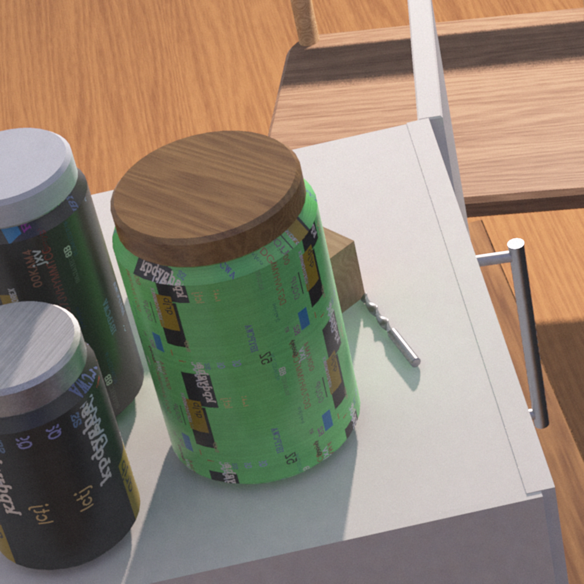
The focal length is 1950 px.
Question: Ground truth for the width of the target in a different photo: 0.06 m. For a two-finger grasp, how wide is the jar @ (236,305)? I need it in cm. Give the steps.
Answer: Distance from the camera: about 84.0 cm
Endpoints: (139, 336), (333, 278)
Span in the image = sqrt((333 - 139)^2 + (336 - 278)^2) = 202 px
Actual span = distance from the camera * span in the image / focal length = 84.0 * 202 / 1950 = 8.7 cm
